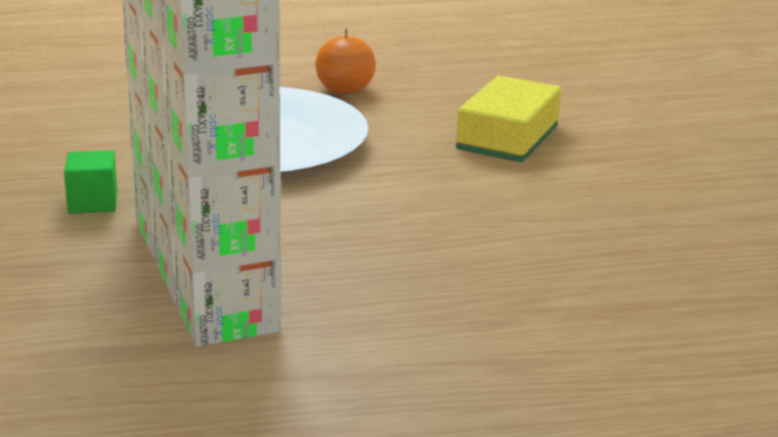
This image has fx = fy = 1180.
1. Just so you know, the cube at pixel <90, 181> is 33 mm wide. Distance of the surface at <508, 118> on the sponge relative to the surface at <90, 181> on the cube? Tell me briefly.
I get 295 mm.
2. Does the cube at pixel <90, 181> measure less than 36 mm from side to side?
yes
